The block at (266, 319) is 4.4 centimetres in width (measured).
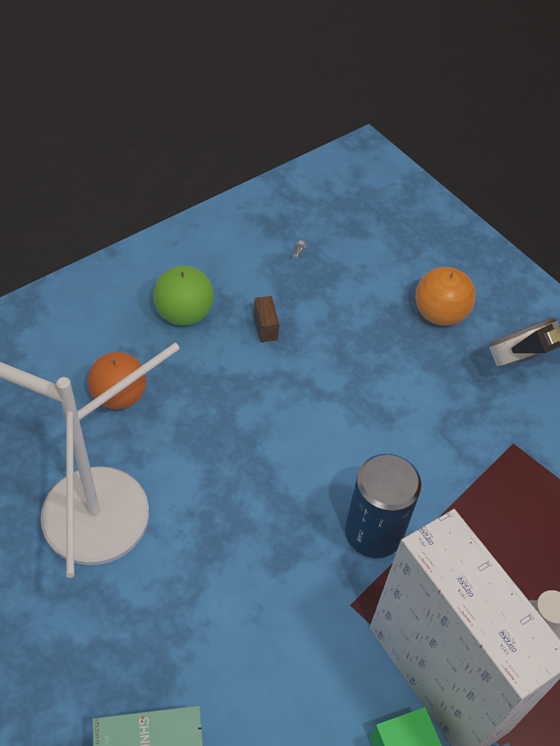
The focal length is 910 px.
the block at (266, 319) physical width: 4.4 centimetres.
